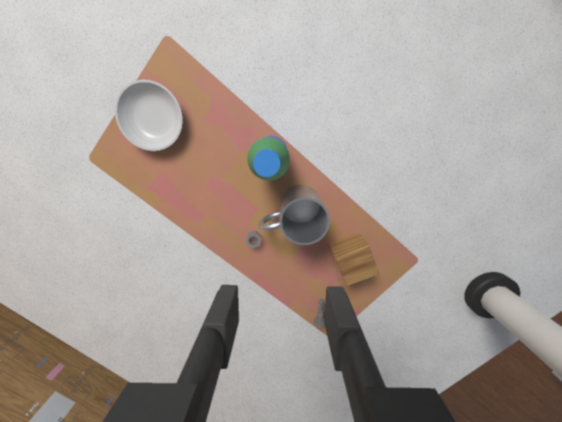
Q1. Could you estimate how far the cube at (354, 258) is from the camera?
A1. approximately 41.6 centimetres

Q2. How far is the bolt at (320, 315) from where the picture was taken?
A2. approximately 49.5 centimetres

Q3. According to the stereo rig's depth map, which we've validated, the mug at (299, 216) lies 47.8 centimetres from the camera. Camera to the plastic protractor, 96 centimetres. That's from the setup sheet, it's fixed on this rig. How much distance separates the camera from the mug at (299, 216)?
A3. 47.8 centimetres

